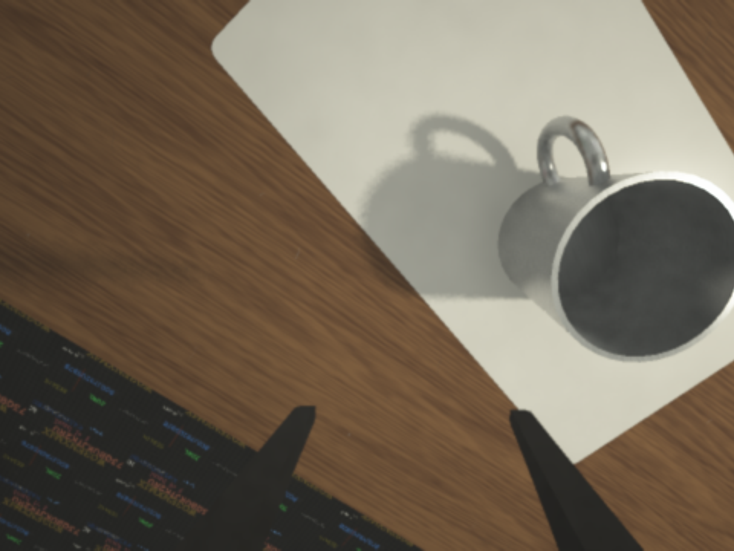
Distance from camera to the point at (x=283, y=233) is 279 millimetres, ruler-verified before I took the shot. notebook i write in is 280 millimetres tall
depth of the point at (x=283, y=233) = 279 millimetres
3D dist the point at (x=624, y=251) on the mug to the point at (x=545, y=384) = 121 millimetres
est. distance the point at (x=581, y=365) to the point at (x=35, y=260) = 431 millimetres
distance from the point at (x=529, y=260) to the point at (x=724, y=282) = 91 millimetres
